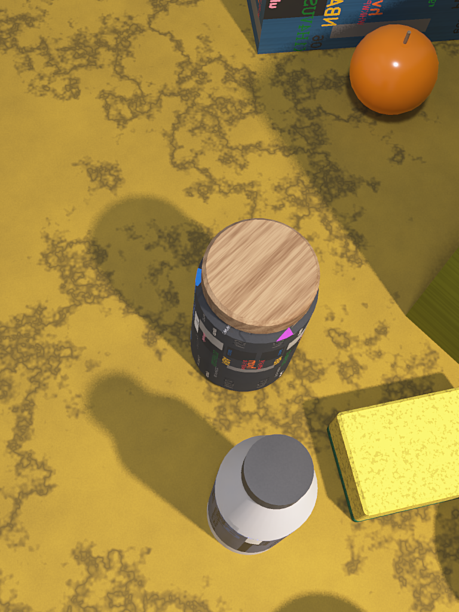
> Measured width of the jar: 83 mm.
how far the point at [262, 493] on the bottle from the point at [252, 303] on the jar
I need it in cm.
~12.9 centimeters
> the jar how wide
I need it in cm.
8.3 centimeters
